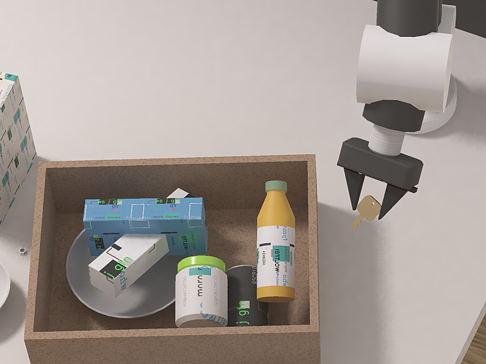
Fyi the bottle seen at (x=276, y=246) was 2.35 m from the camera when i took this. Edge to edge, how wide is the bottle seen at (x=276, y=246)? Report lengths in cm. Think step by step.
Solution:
Distance from the camera = 235.0 cm (from the question)
Opposite edges: (257, 241), (294, 241)
Apparent size = 294 - 257 = 37 px
Focal length ≈ 1990 px
Actual size = distance from the camera × apparent size / focal length = 235.0 × 37 / 1990 = 4.4 cm
